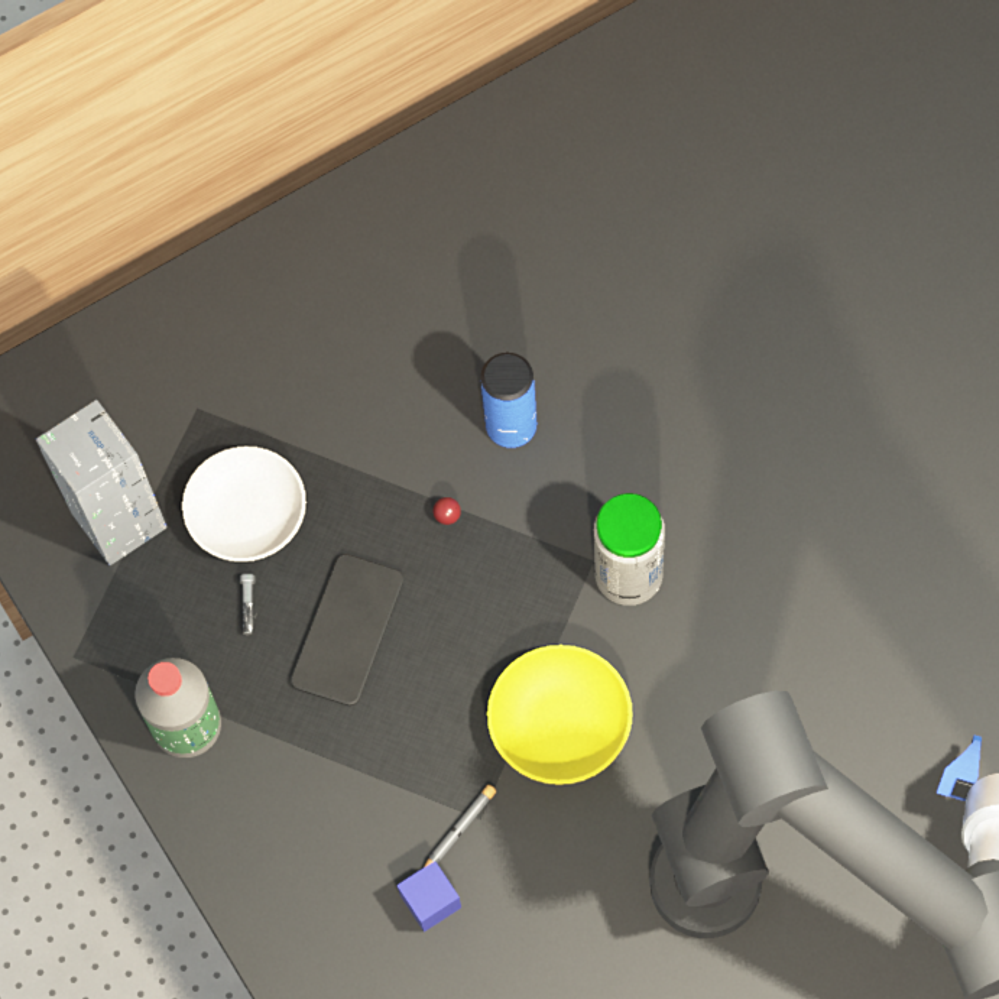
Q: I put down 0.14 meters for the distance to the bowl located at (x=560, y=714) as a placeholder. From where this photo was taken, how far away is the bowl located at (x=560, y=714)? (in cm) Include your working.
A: Physical size ≈ 14.2 cm
Edge pixels: (489, 714), (631, 714)
Apparent size = 631 - 489 = 142 px
Focal length ≈ 2990 px
Distance = focal length · physical size / apparent size = 2990 · 14.2 / 142 = 299.0 cm
